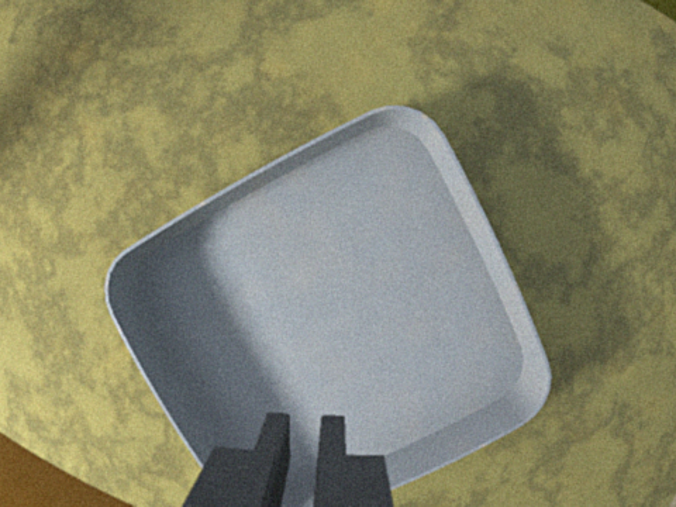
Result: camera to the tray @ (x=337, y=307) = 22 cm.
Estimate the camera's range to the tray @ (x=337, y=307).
22 cm

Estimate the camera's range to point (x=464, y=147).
roughly 21.4 cm

